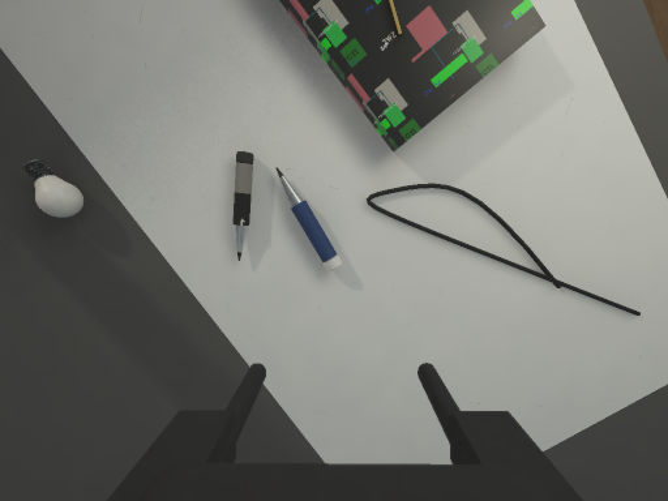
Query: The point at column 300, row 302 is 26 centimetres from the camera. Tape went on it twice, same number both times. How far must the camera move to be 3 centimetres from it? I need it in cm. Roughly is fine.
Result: 23
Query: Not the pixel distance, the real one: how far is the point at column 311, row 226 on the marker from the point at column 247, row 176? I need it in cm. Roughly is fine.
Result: 6
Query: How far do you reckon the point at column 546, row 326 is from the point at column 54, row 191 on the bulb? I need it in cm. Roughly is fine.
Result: 41
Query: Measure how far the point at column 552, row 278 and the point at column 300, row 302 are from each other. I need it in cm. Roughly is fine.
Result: 22
